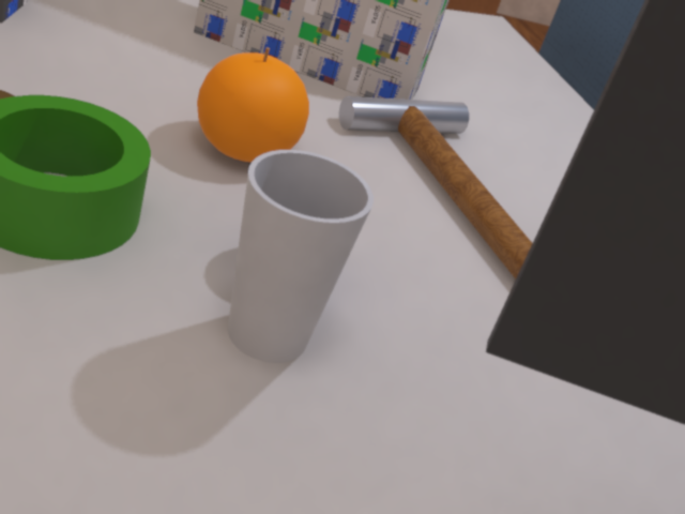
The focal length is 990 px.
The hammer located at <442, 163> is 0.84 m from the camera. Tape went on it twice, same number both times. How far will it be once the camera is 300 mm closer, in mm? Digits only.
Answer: 540
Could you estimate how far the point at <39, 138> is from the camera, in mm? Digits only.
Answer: 694
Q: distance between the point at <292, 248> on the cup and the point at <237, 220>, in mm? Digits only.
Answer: 185
